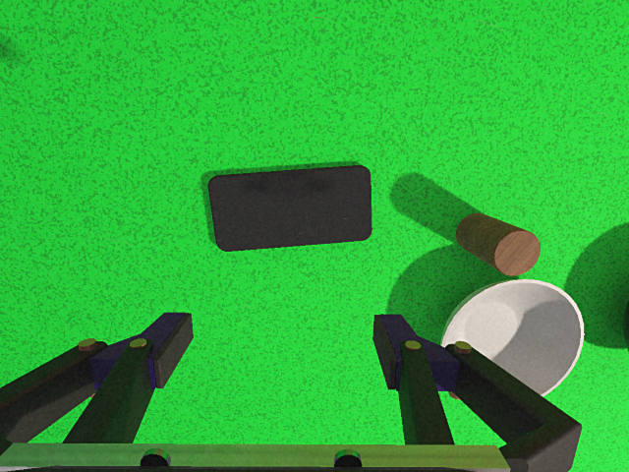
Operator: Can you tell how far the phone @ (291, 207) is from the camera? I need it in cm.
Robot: 31.4 cm
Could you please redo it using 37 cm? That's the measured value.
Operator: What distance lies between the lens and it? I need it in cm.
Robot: 37 cm
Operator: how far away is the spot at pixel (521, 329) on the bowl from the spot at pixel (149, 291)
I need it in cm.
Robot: 44.4 cm
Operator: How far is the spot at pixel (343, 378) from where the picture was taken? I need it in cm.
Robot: 44 cm
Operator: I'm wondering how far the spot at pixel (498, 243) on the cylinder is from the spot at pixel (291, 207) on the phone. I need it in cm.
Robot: 20.2 cm
